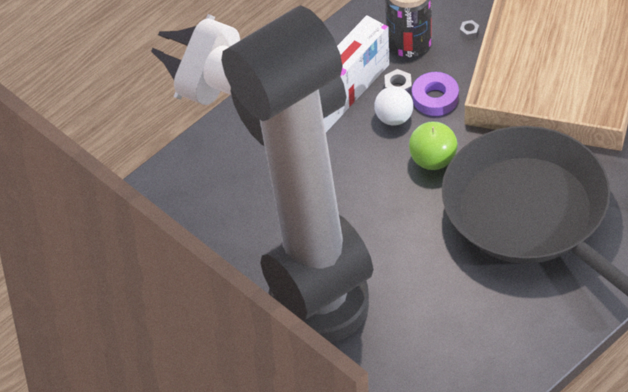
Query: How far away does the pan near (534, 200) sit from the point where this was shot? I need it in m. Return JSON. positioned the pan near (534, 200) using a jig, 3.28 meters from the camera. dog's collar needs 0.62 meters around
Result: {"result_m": 3.28}
